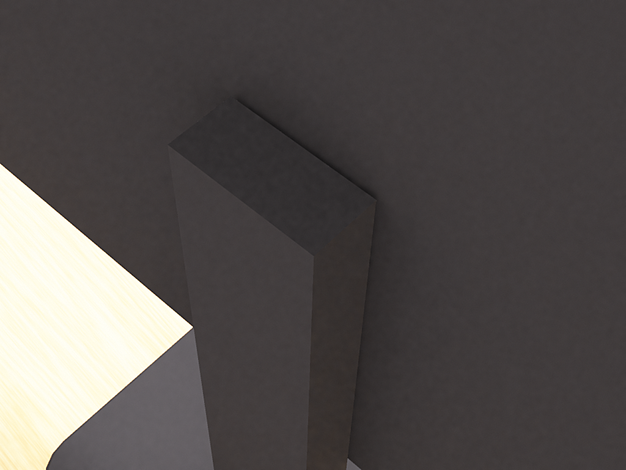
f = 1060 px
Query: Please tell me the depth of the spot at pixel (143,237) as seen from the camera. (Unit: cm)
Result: 43.5 centimetres.
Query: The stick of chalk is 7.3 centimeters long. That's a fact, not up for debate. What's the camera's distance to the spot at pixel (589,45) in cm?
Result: 20 centimetres.
